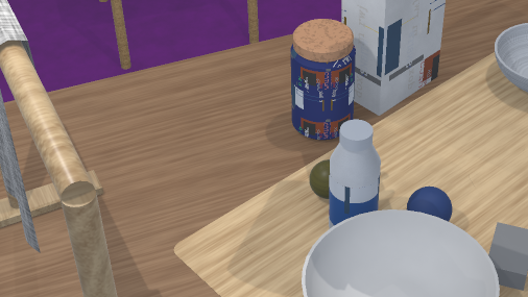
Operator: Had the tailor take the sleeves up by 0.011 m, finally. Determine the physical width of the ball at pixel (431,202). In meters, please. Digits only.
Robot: 0.04
